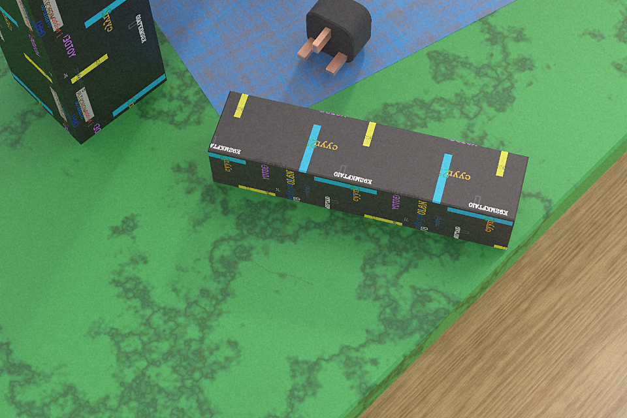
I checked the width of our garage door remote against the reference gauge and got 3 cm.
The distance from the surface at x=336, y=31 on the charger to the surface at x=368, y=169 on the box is 10.8 cm.
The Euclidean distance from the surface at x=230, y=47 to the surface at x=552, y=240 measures 94.8 cm.
